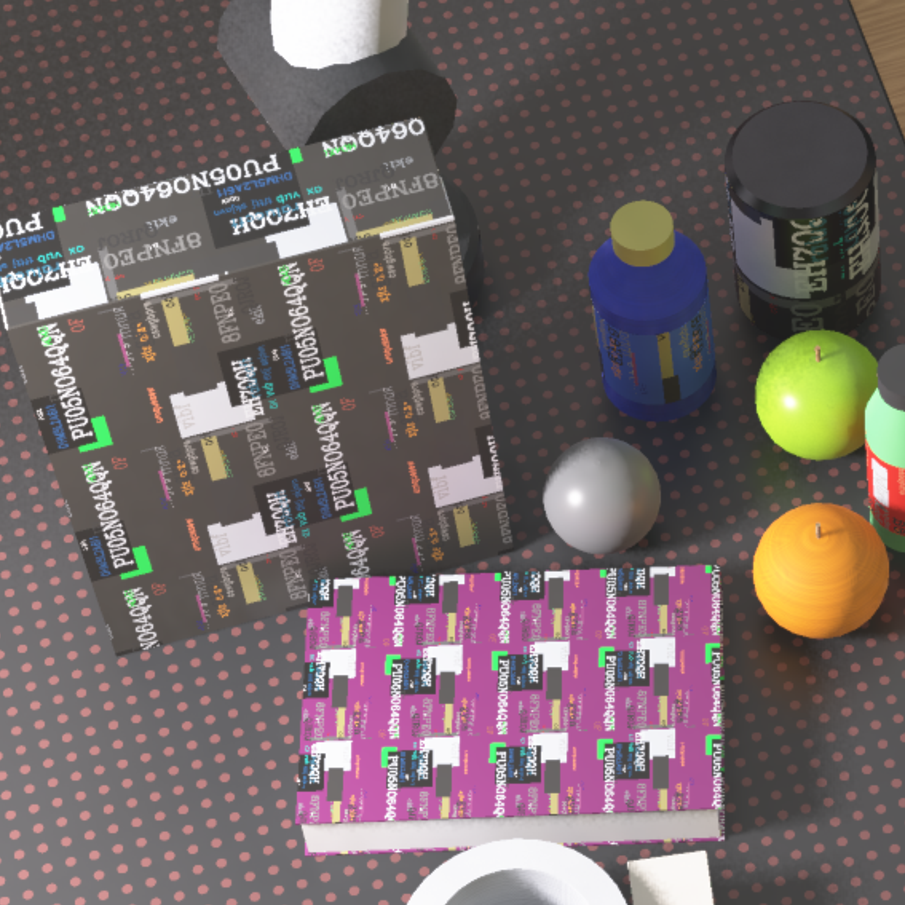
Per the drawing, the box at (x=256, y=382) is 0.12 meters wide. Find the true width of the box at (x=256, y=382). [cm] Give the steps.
Actual size ≈ 12.0 cm (as stated)
So the width is 12.0 cm.
